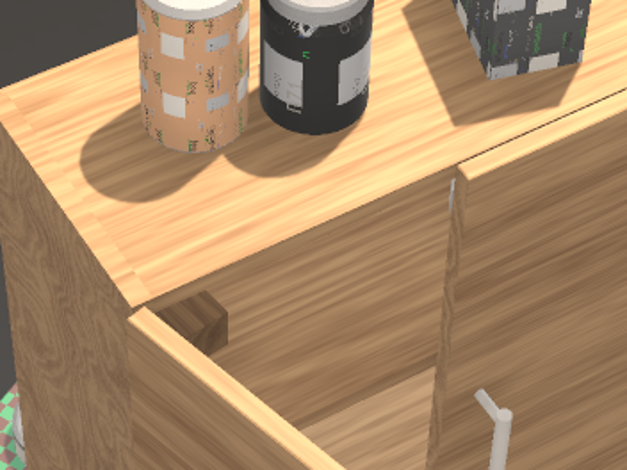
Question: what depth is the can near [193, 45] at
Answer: Somewhere near 4.6 feet.

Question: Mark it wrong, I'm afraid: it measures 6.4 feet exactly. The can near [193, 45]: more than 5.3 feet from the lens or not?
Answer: Yes.

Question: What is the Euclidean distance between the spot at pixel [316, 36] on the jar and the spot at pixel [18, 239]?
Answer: It comes to 1.2 feet.

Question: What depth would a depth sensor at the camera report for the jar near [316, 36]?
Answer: The camera is 6.5 feet from the jar near [316, 36].

